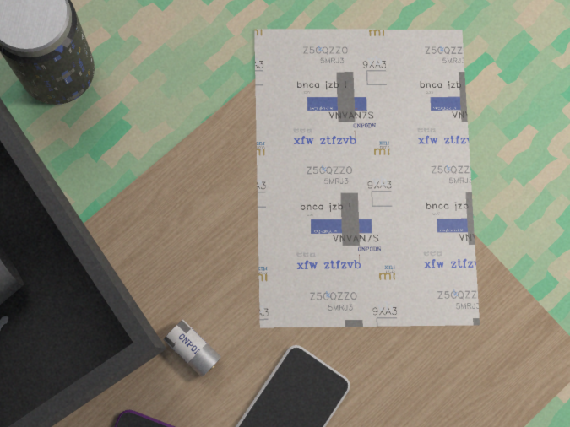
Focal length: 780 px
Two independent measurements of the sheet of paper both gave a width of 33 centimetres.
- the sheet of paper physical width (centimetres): 33
